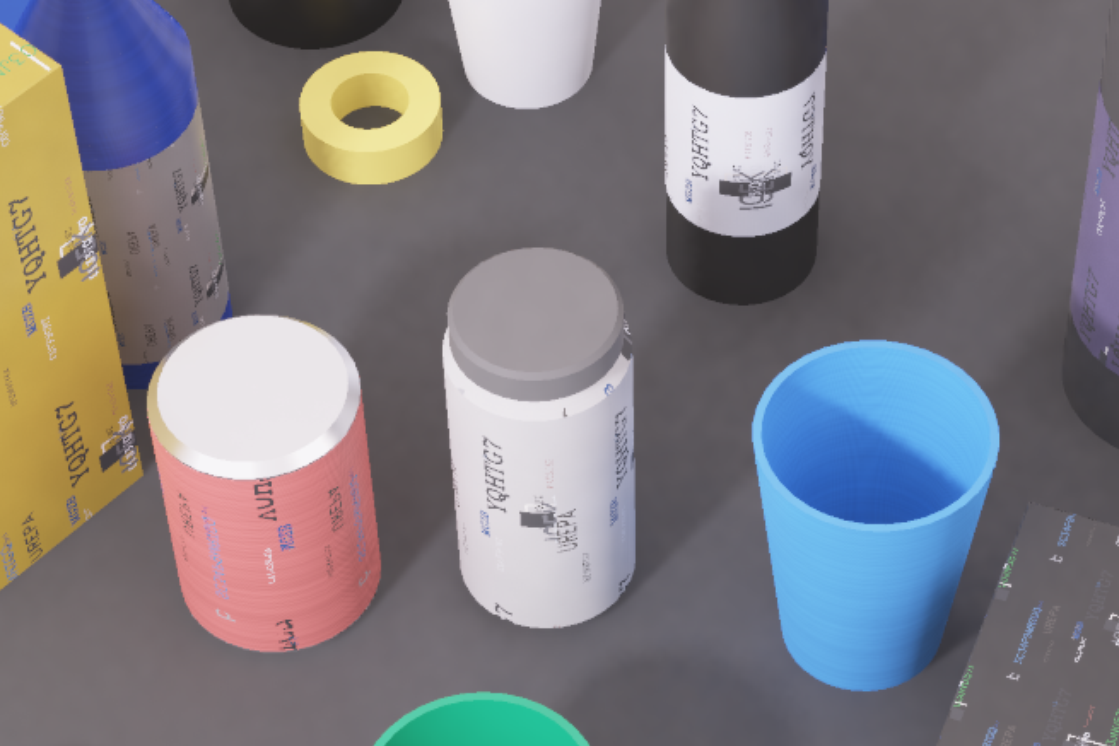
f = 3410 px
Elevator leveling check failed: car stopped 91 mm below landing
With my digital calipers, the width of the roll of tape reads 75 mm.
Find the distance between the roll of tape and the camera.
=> 1812 mm
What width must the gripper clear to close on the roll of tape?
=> 75 mm
